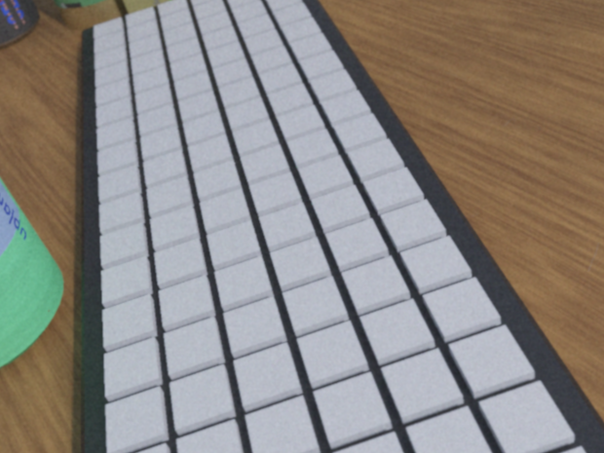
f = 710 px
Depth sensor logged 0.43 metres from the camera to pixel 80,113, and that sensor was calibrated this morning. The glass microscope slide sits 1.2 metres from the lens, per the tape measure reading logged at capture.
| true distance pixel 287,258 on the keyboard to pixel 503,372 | 0.092 metres |
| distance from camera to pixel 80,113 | 0.43 metres |
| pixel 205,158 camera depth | 0.328 metres |
